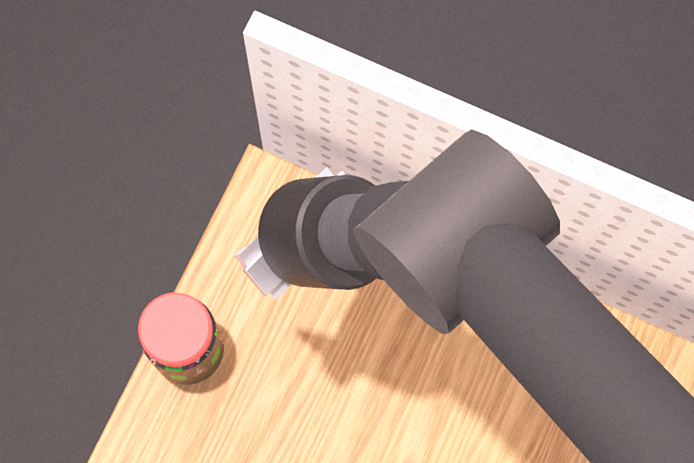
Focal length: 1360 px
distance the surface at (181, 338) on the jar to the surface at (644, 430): 49.4 cm.
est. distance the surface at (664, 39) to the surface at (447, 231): 131.1 cm.
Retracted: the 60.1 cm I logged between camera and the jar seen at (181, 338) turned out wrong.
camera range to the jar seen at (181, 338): 104.2 cm.
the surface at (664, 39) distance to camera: 191.7 cm.
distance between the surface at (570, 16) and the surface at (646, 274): 85.3 cm.
